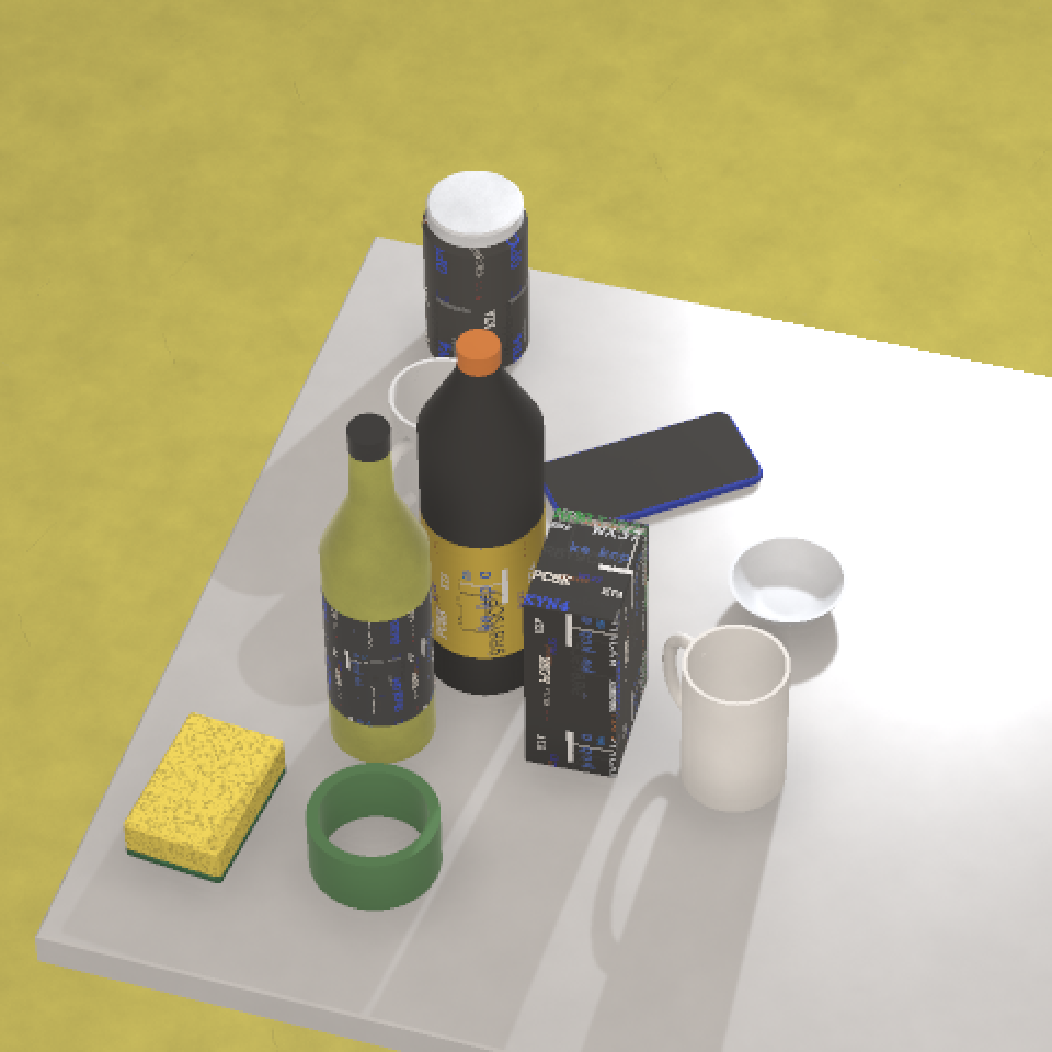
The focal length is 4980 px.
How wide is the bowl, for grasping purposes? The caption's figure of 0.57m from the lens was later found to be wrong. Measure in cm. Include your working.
Distance from the camera ≈ 362.1 cm
Edges: (728, 580), (847, 580)
Size in pixels = 847 - 728 = 119 px
Actual size = distance from the camera · size in pixels / focal length = 362.1 · 119 / 4980 = 8.7 cm
